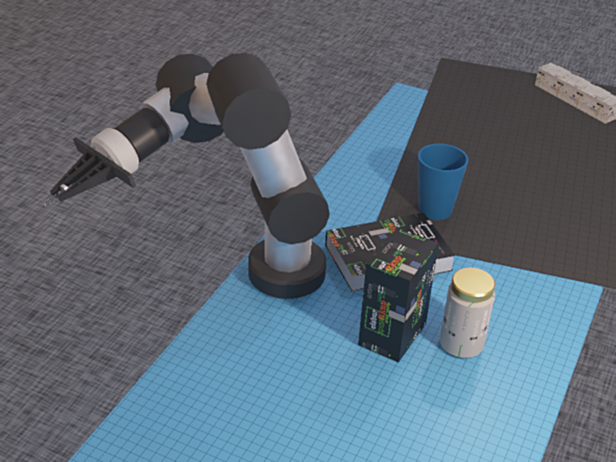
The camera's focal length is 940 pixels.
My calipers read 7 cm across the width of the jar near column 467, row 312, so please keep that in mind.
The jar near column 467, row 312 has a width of 7 cm.
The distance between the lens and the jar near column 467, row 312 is 143 cm.
